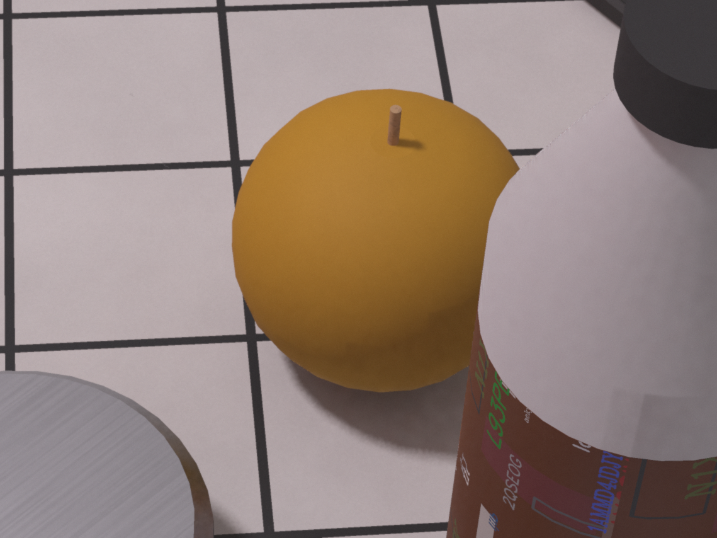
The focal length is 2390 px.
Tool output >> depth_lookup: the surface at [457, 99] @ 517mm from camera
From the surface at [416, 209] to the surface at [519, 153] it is 85mm.
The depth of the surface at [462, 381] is 466mm.
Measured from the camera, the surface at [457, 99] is 517mm away.
